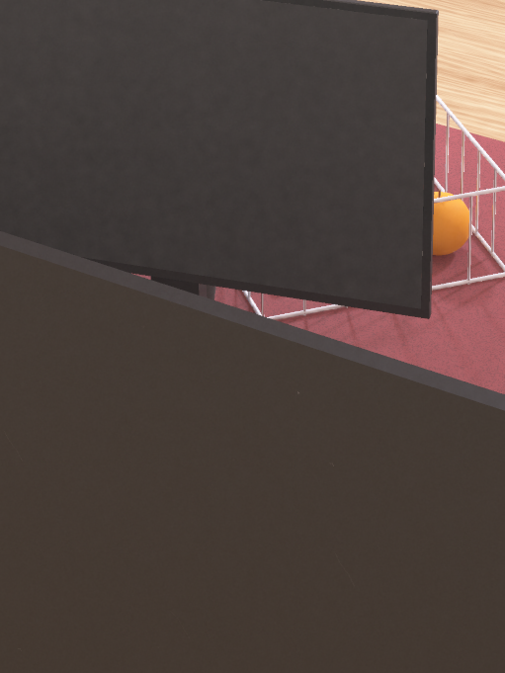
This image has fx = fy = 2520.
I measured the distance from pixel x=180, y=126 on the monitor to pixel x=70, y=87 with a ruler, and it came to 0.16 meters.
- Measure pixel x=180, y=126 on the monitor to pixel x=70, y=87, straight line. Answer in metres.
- 0.16 meters.
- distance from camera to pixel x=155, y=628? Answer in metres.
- ~3.02 meters.
